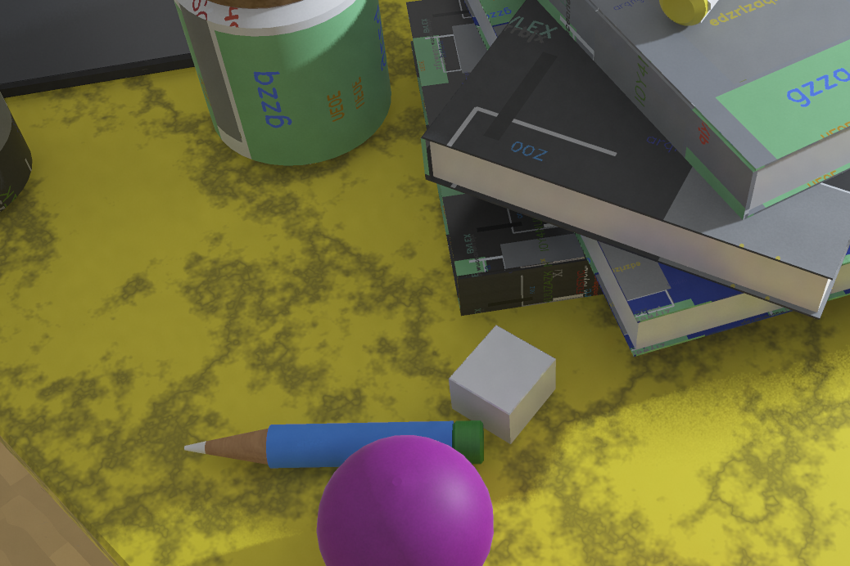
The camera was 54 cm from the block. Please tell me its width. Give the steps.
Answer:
Depth ≈ 54.0 cm (given)
Endpoints: (469, 356), (537, 410)
Apparent span = √((537 − 469)² + (410 − 356)²) = 87 px
Focal length ≈ 1130 px
Actual span = depth × apparent span / focal length = 54.0 × 87 / 1130 = 4.2 cm
